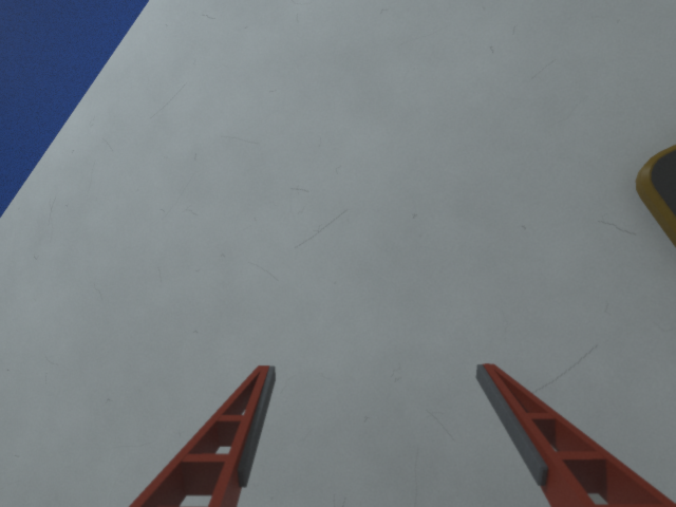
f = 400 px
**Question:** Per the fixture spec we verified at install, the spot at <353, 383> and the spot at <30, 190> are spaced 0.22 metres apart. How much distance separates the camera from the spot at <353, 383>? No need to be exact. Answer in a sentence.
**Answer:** It's 0.15 metres away.

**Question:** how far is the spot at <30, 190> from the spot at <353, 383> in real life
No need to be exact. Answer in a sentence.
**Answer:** You said it's 0.22 metres.

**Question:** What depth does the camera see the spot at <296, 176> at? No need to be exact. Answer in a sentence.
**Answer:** It's 0.18 metres away.

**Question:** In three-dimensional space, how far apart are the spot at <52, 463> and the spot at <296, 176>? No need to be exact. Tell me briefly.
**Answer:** 0.18 metres

